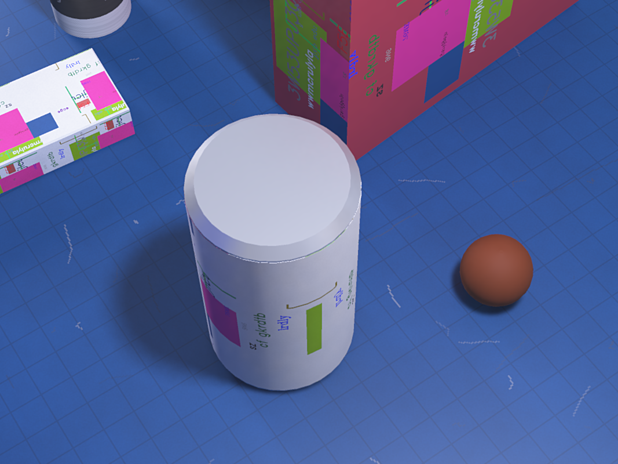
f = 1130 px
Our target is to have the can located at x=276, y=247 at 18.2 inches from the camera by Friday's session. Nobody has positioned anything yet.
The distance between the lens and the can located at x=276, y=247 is 15.8 inches.
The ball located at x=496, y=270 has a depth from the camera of 19.7 inches.
